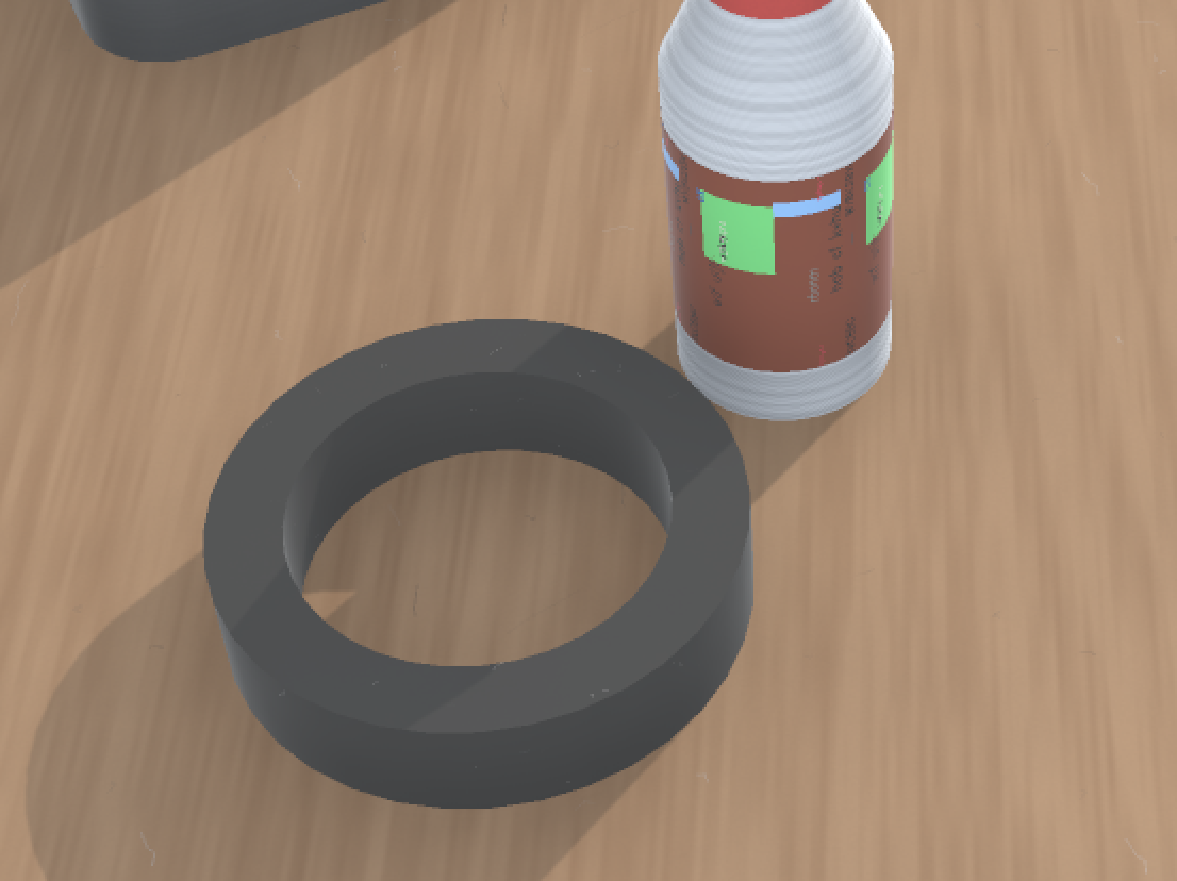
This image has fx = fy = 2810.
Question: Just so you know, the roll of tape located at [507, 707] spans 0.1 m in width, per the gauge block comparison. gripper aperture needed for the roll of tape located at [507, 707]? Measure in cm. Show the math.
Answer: Real size = 10.0 cm (your figure)
Answer: 10.0 cm
